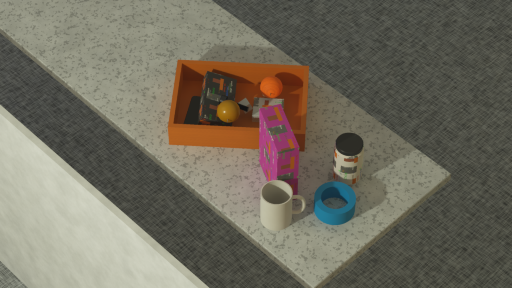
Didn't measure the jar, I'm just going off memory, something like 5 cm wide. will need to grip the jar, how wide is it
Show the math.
Distance from the camera: about 351.1 cm
Endpoints: (333, 157), (363, 159)
Size in the image = sqrt((363 - 333)^2 + (159 - 157)^2) = 30 px
Focal length: about 1310 px
Real size = distance from the camera * size in the image / focal length = 351.1 * 30 / 1310 = 8.0 cm
